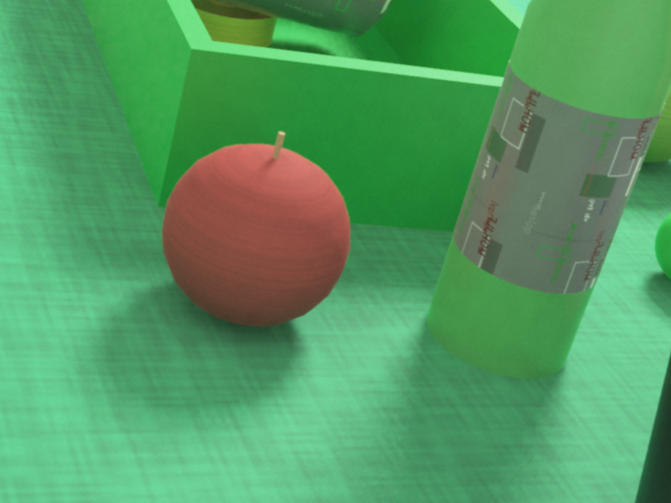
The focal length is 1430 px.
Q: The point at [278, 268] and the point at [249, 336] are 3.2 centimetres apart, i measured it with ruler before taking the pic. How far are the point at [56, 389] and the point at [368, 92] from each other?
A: I get 16.1 centimetres.
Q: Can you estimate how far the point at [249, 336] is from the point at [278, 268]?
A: 3.2 centimetres, going by the figure you gave.
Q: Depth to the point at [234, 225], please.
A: The camera is 39.2 centimetres from the point at [234, 225].
